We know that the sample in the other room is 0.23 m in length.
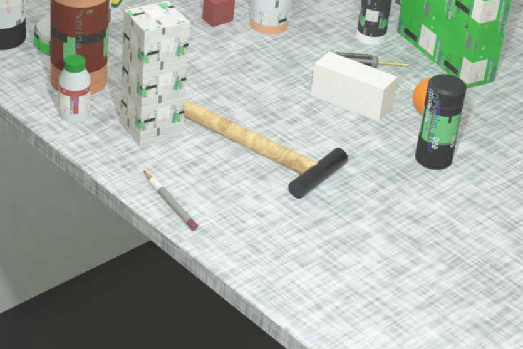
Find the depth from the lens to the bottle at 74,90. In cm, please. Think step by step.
True span ≈ 10.3 cm
Opposite edges: (74, 54), (74, 122)
Span in the image = 122 − 54 = 68 px
Focal length ≈ 1420 px
Depth = focal length × true span / span in the image = 1420 × 10.3 / 68 = 215.1 cm
